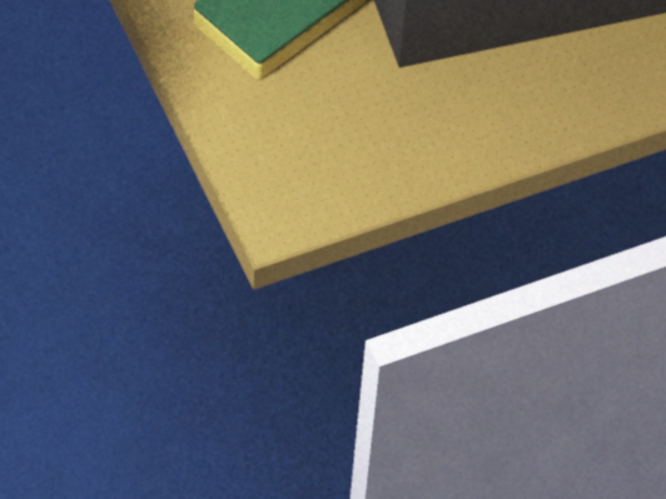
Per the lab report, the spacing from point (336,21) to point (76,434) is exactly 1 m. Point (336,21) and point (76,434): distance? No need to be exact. 1 m.
